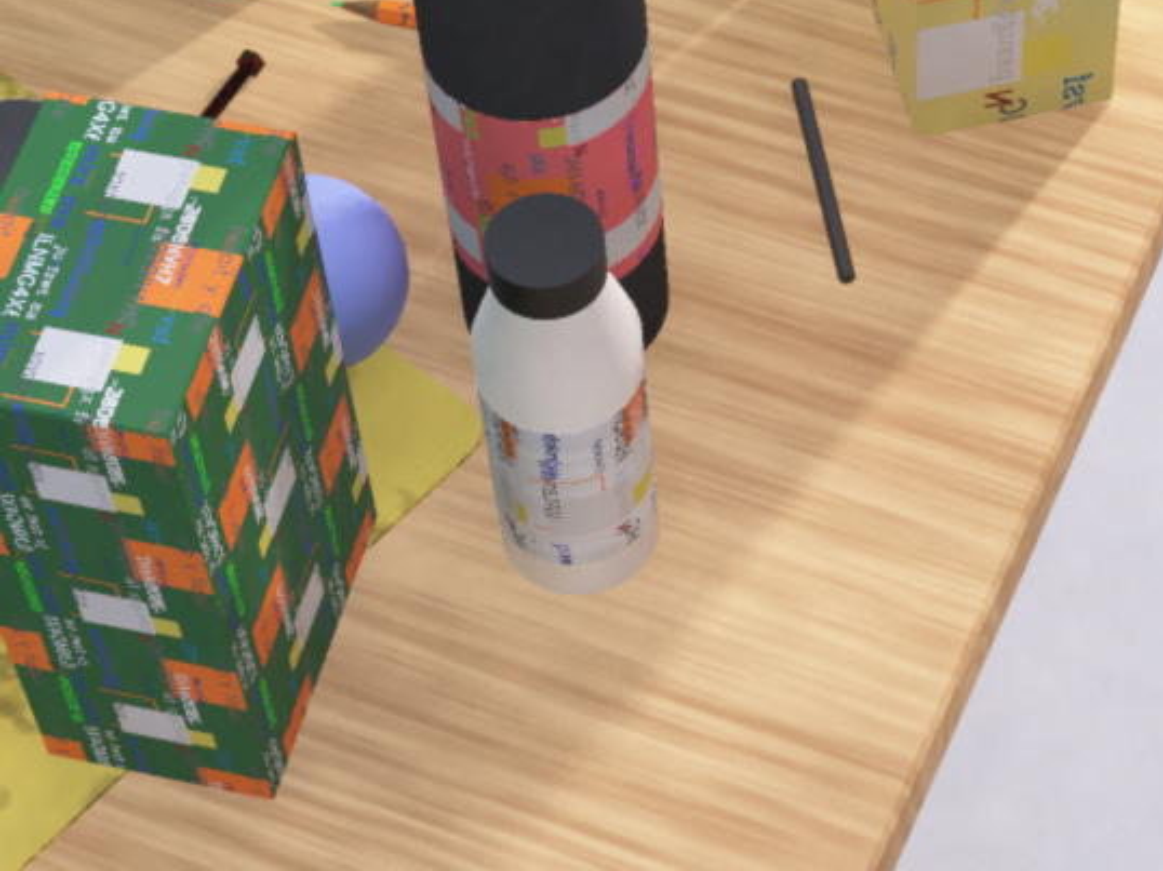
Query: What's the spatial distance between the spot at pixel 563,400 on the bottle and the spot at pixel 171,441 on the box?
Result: Approximately 5 inches
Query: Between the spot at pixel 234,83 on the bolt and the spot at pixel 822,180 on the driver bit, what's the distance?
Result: Approximately 7.2 inches
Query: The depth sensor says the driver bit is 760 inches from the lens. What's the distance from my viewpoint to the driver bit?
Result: It looks closer to 39.4 inches, so I'd double-check that 760 inches.
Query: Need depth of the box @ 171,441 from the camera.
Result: Approximately 29.9 inches
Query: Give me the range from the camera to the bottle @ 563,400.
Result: Approximately 33.6 inches
